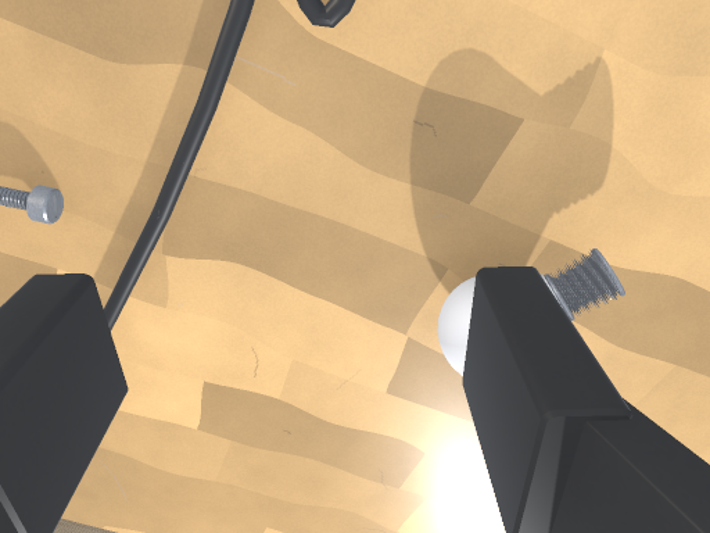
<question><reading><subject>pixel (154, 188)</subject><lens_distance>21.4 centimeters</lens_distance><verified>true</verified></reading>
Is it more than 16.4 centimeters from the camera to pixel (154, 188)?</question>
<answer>Yes.</answer>
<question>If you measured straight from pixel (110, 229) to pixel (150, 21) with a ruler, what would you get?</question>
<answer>9.2 centimeters</answer>
